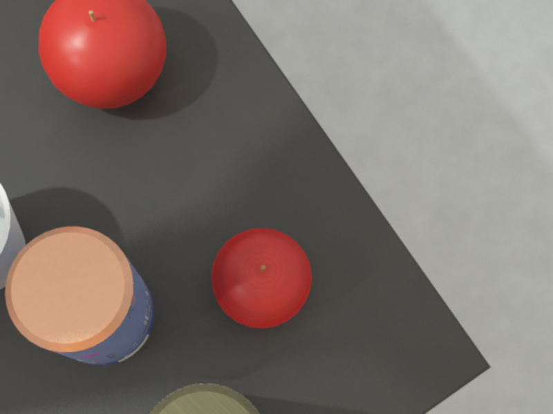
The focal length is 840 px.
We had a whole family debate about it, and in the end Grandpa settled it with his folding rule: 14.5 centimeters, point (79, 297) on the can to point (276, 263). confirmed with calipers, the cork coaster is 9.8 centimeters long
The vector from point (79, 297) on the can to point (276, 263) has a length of 14.5 centimeters.
